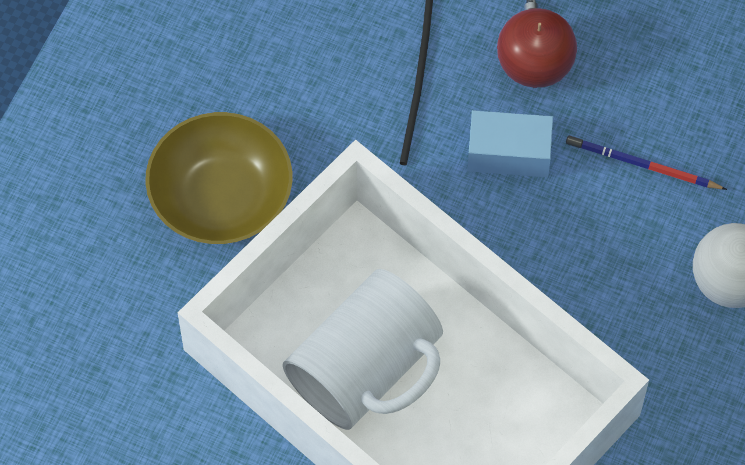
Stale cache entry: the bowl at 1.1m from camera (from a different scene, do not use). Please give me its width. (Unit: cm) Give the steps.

Distance: about 213.3 cm
Edges: (145, 178), (291, 178)
Size in the image = 291 - 145 = 146 px
Focal length: about 2680 px
Real size = distance * size in the image / focal length = 213.3 * 146 / 2680 = 11.6 cm
